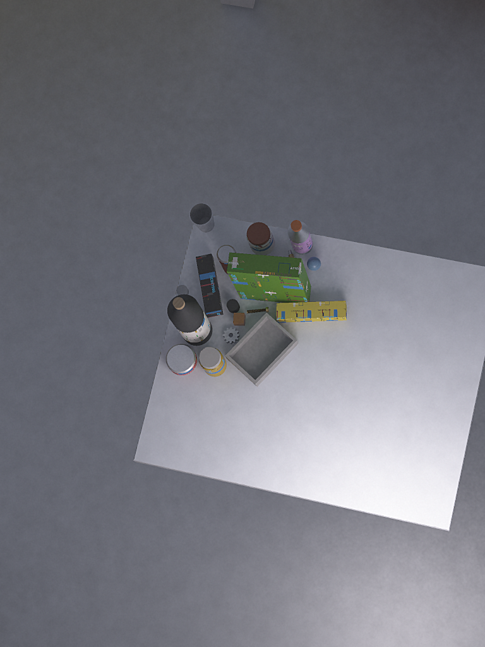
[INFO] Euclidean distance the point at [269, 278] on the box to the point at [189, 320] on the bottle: 0.24 m.
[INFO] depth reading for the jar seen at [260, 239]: 4.43 m.
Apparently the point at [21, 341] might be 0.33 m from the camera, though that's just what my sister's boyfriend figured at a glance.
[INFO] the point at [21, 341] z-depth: 5.55 m.
